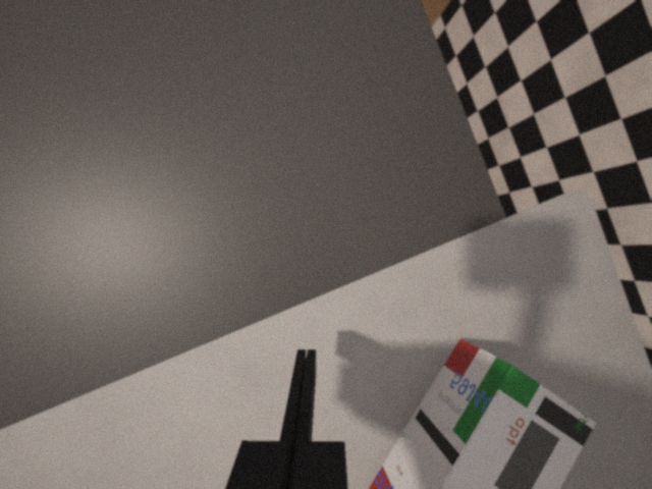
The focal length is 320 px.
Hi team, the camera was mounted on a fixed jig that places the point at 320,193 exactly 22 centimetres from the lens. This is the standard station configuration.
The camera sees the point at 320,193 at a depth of 22 centimetres.
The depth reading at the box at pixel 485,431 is 17 centimetres.
